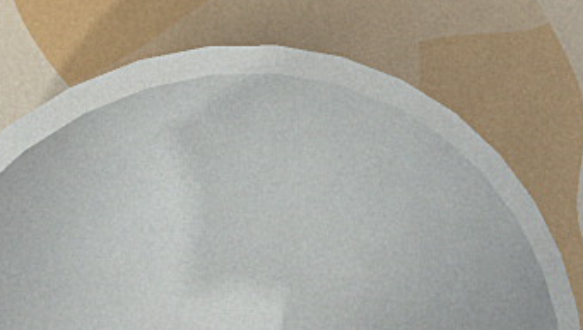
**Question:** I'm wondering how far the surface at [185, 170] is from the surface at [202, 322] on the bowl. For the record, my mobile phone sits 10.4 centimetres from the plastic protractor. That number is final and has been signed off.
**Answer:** 2.1 centimetres.

